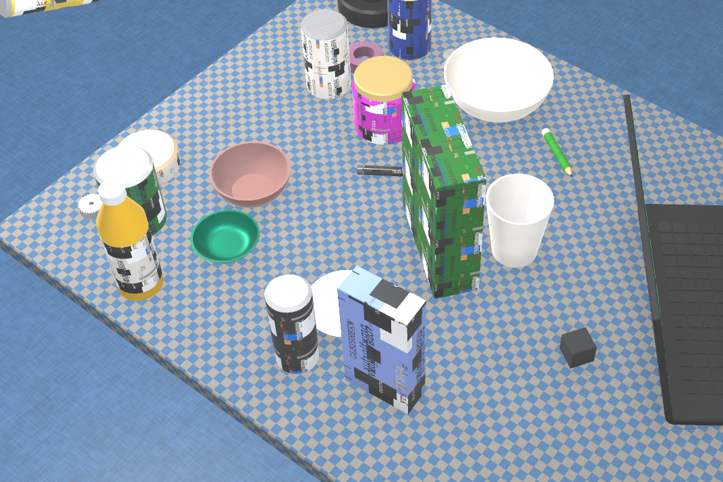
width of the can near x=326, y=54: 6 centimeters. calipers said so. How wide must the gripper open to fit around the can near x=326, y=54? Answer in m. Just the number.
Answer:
0.06
